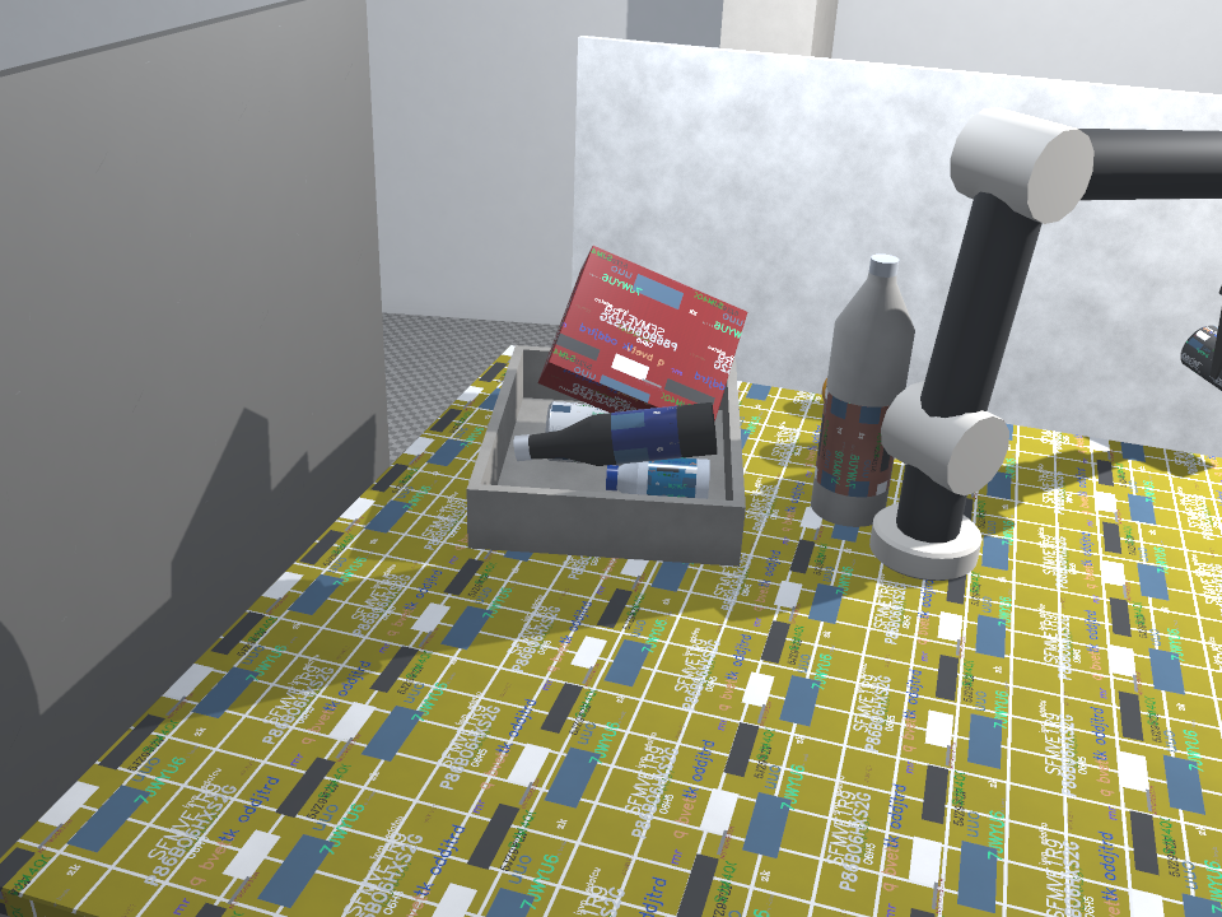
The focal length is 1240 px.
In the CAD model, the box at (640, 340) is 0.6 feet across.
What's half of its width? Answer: That would be 0.3 feet.
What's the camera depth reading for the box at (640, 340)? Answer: Depth: 4.2 feet.
